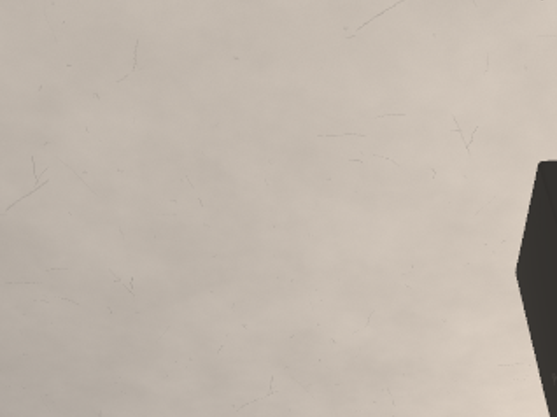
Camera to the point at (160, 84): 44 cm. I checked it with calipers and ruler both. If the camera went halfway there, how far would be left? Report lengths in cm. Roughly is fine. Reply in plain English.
That comes to 22 cm.
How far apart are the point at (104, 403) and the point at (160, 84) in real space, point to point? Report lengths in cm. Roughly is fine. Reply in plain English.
As the crow flies, the point at (104, 403) to the point at (160, 84) is 33 cm.
